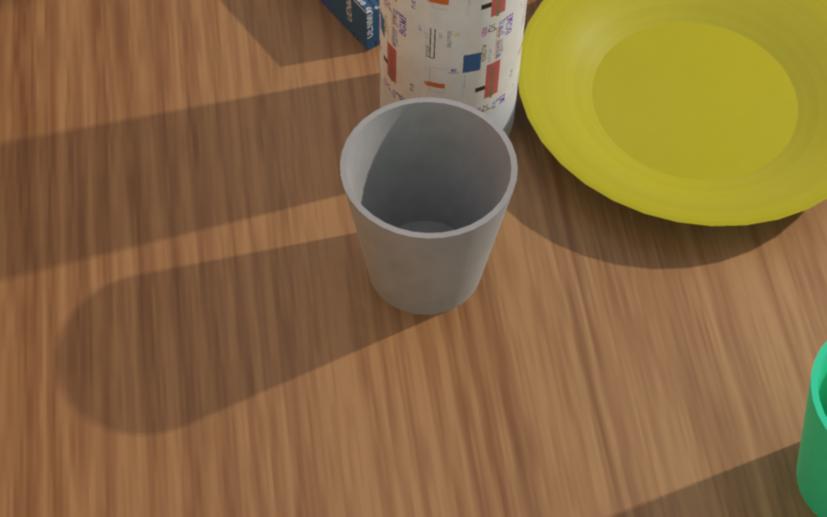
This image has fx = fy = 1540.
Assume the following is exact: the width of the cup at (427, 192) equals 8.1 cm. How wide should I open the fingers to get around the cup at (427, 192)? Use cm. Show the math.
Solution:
Real size = 8.1 cm (from the question)
Answer: 8.1 cm
